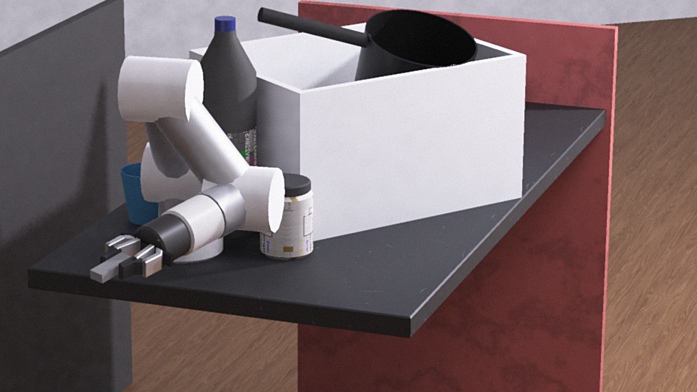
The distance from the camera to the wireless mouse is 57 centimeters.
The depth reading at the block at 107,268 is 296 centimeters.
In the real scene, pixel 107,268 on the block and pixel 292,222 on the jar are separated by 36 centimeters, point to point.
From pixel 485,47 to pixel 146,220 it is 58 centimeters.
